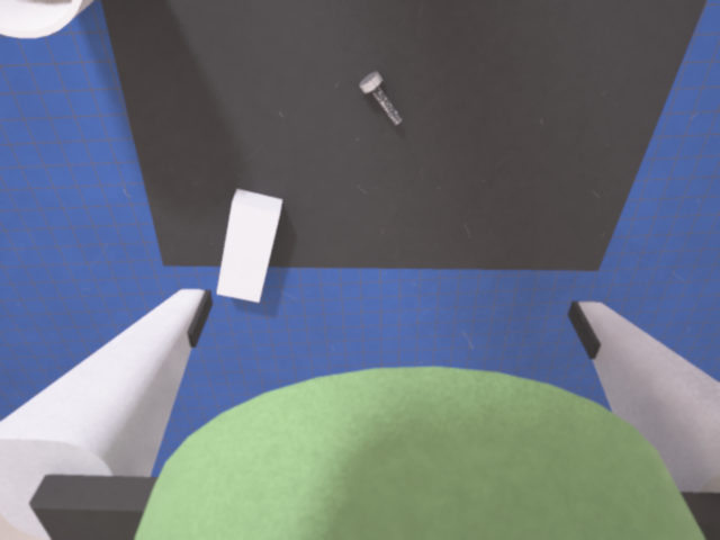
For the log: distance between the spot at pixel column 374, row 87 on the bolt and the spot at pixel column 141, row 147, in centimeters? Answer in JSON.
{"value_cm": 16.9}
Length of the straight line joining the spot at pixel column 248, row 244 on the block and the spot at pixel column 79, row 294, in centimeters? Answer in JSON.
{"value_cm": 16.7}
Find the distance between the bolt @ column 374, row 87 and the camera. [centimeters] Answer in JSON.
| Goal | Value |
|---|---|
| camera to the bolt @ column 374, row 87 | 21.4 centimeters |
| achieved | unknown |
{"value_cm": 32}
